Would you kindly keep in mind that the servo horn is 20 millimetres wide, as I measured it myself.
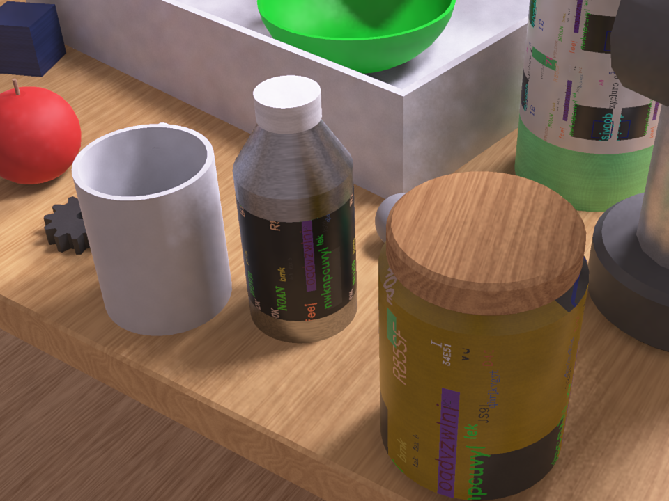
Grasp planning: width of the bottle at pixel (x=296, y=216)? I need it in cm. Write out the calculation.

Depth: about 44.7 cm
Opposite edges: (237, 211), (354, 207)
Size in pixels = sqrt((354 - 237)^2 + (211 - 207)^2) = 117 px
Focal length: about 950 px
Physical size = depth * size in pixels / focal length = 44.7 * 117 / 950 = 5.5 cm
